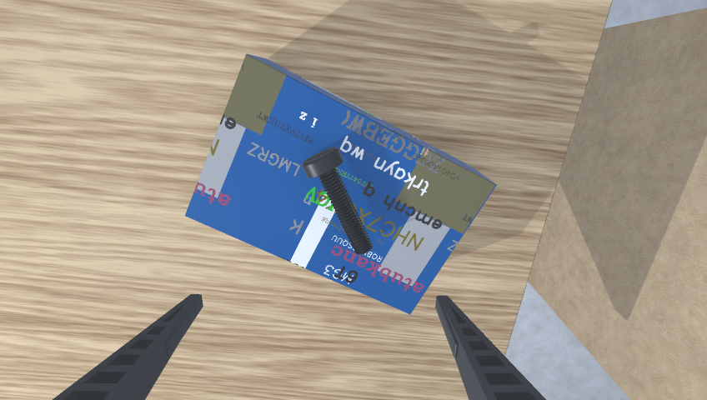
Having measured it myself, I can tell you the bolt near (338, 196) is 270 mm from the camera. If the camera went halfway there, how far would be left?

135 mm

